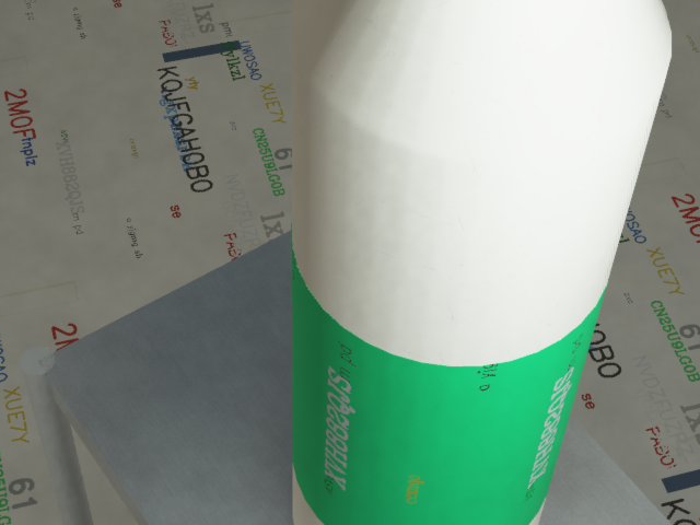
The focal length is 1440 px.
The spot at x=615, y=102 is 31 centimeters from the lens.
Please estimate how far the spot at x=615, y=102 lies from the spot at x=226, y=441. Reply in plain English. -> I get 26.3 centimeters.
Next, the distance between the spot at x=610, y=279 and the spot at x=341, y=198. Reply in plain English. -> It comes to 96.7 centimeters.
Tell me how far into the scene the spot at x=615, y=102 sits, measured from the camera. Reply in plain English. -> Based on your figure, 31 centimeters.
